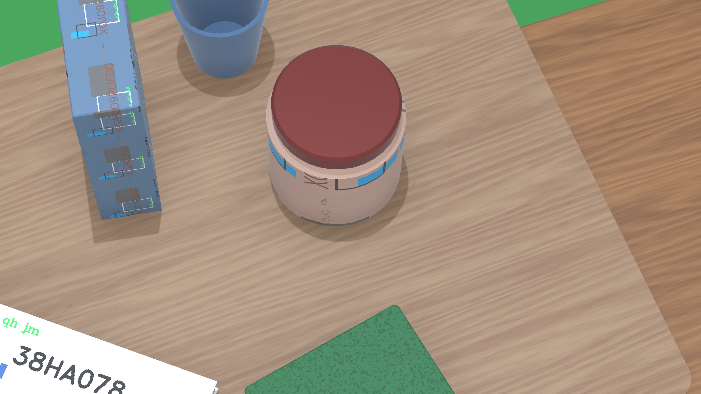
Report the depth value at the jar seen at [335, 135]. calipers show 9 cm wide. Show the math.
Real span ~ 9.0 cm, as given
Edge pixels: (267, 136), (404, 136)
Span in the image = 404 - 267 = 137 px
Focal length ~ 1740 px
Depth = focal length * real span / span in the image = 1740 * 9.0 / 137 = 114.3 cm
